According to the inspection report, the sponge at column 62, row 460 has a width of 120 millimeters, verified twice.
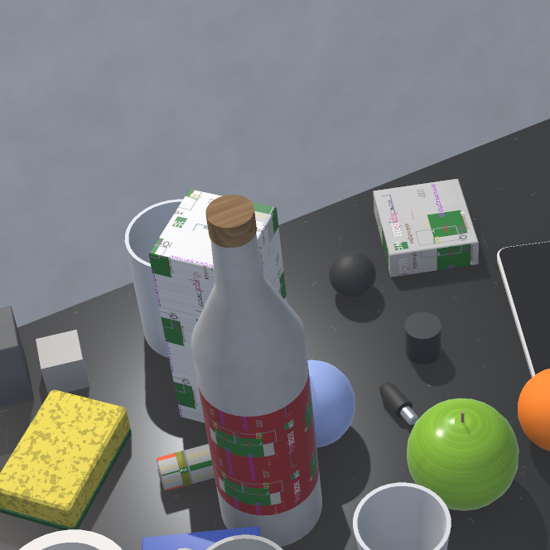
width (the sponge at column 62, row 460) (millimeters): 120
